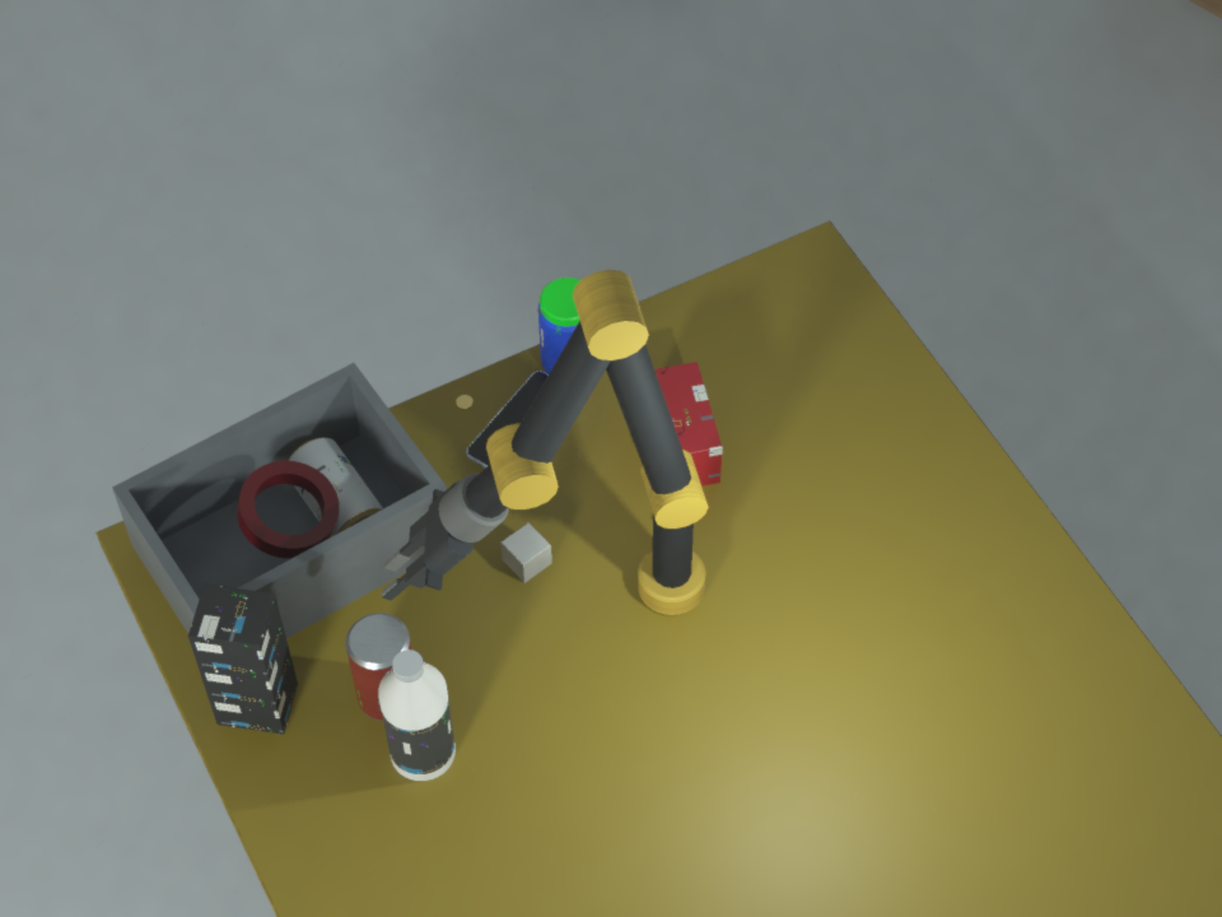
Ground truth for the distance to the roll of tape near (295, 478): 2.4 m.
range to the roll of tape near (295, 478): 2.4 m
